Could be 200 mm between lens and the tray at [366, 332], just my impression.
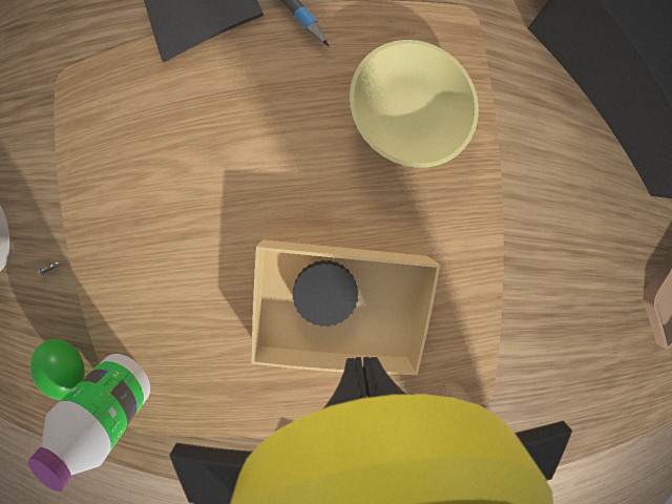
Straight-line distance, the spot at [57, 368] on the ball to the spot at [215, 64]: 281 mm.
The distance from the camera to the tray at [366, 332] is 260 mm.
